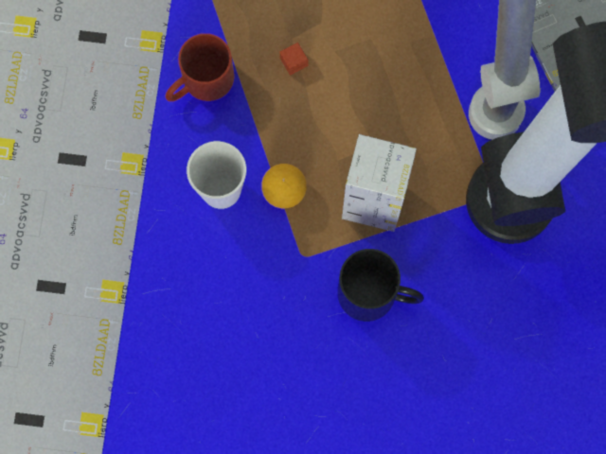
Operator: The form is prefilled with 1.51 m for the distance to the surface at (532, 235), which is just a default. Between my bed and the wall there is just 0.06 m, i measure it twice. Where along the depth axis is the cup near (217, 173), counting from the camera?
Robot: Approx. 1.99 m.
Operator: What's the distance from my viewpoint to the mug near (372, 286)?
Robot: Approx. 1.95 m.
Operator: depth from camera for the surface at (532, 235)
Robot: Approx. 1.94 m.
